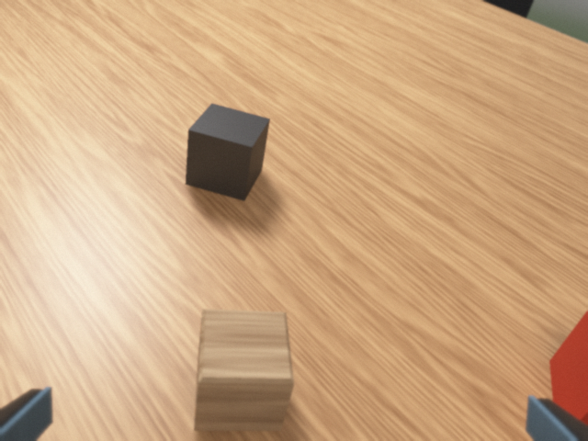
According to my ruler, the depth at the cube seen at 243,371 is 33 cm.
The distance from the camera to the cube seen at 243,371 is 33 cm.
